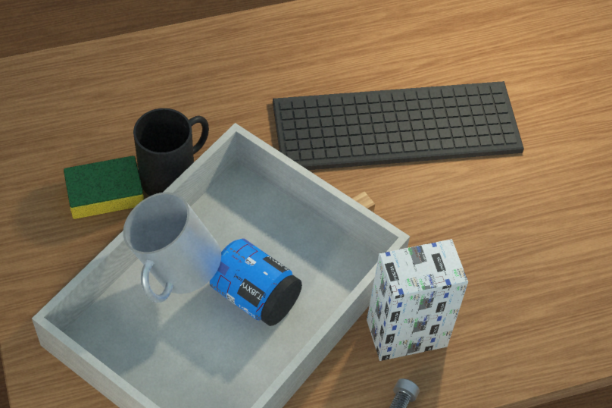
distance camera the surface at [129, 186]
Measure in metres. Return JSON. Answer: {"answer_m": 1.58}
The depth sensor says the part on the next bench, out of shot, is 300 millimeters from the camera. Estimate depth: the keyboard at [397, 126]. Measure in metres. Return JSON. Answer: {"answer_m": 1.68}
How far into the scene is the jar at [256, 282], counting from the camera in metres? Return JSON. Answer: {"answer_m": 1.45}
